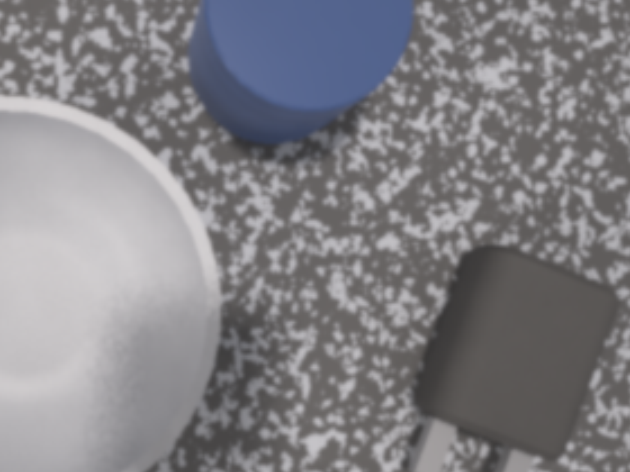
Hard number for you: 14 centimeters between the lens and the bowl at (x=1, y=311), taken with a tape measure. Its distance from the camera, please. 14 centimeters
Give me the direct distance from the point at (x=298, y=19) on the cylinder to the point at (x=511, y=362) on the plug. About 7.6 centimeters
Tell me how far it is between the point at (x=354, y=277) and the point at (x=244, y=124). About 4.1 centimeters
